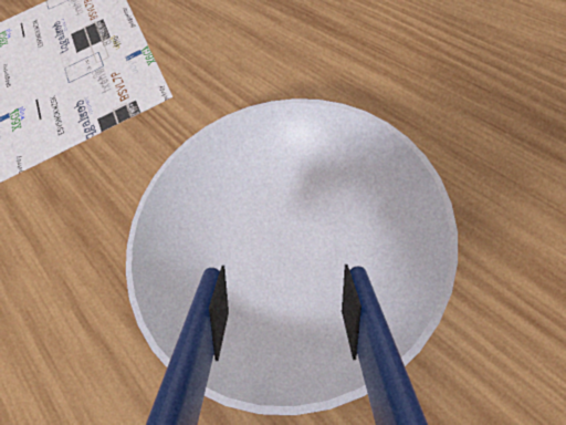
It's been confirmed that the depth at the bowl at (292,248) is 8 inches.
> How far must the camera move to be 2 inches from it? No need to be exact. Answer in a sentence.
Going by the figure you gave, it's 6 inches.
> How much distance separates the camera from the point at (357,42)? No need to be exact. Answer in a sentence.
The scene depth at the point at (357,42) is 11 inches.
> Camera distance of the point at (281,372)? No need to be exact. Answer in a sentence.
The point at (281,372) is at a depth of 6 inches.
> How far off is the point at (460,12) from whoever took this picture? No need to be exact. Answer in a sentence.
The depth of the point at (460,12) is 11 inches.
